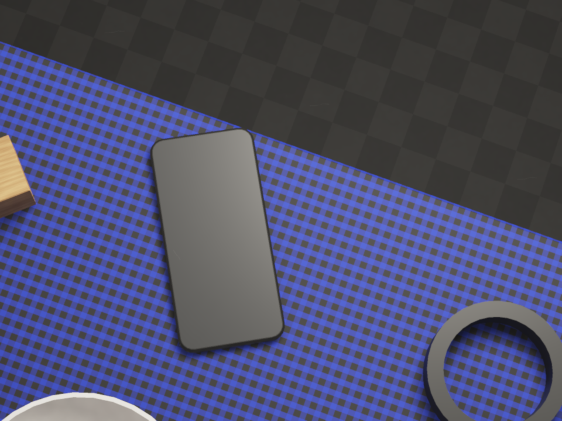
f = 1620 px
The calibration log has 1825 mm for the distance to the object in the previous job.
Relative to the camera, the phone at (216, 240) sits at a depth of 1152 mm.
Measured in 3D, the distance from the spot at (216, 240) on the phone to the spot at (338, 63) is 1035 mm.
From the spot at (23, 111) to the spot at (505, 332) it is 381 mm.
